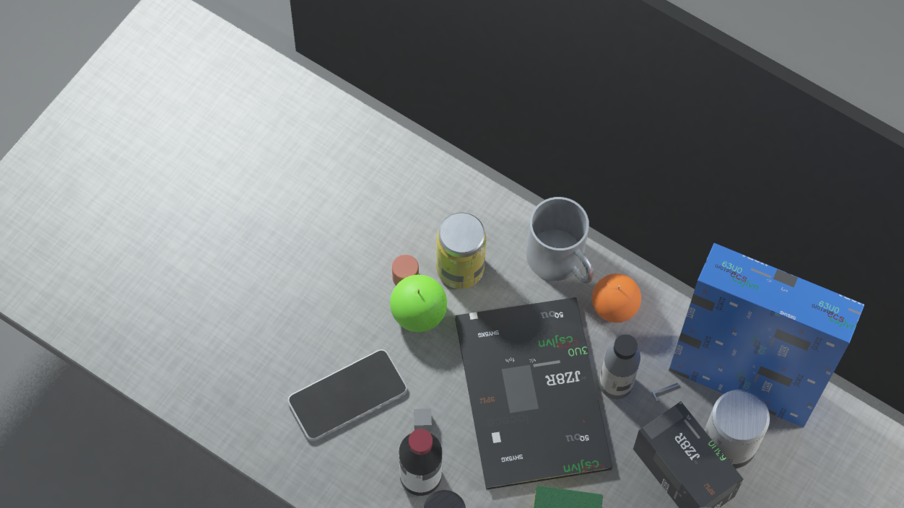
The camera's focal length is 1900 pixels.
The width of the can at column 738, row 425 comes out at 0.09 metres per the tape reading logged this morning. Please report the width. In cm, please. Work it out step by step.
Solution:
True span ~ 9.0 cm (given)
No estimate is needed, so the answer is 9.0 cm.
